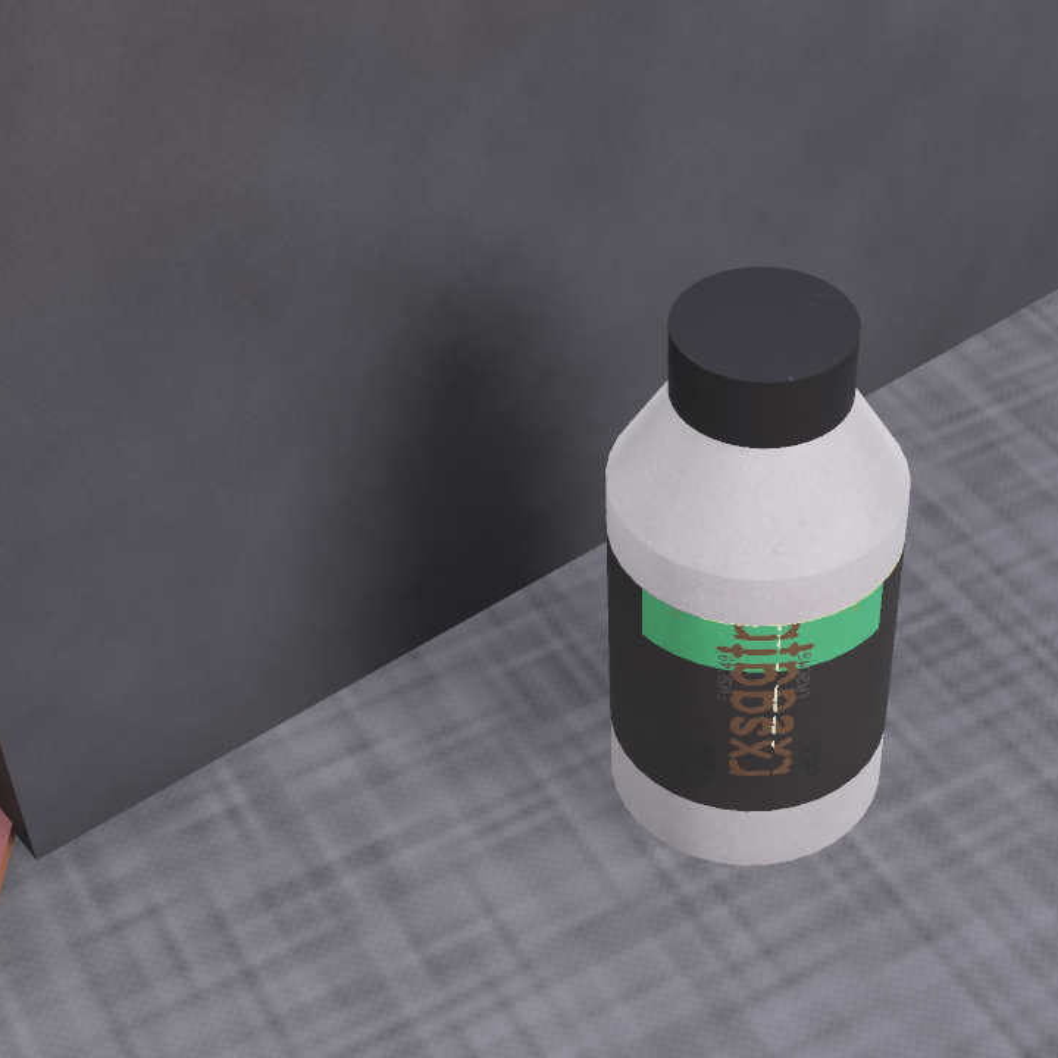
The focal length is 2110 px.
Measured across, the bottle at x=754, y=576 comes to 4.9 cm.
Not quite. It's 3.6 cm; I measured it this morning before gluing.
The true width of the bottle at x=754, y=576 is 3.6 cm.
